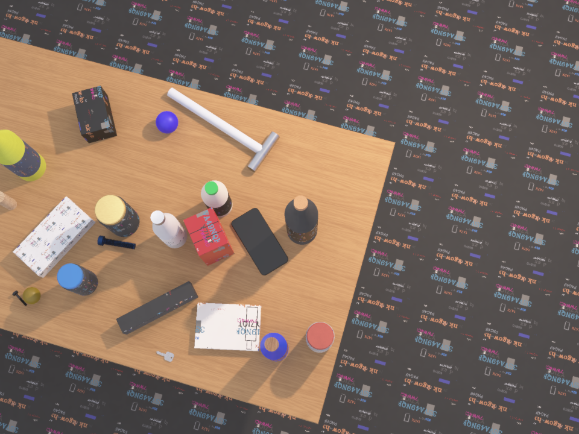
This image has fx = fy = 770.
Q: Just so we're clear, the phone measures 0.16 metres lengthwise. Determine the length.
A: 0.16 metres
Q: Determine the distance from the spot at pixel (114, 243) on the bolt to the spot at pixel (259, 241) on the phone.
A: around 0.36 metres
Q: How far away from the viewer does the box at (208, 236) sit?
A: around 1.78 metres
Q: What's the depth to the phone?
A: around 1.93 metres
